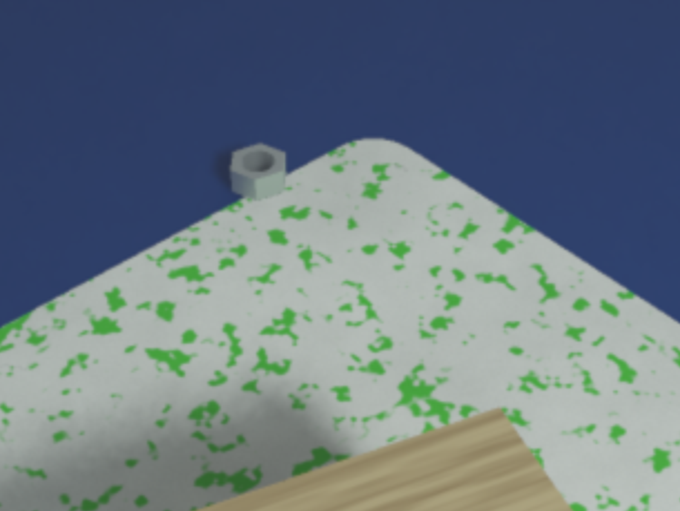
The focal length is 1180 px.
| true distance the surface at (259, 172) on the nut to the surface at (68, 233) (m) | 0.061 |
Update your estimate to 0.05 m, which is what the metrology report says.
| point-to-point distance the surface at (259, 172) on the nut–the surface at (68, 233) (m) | 0.05 |
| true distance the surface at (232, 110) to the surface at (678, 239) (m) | 0.125 |
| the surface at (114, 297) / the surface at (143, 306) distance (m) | 0.008 |
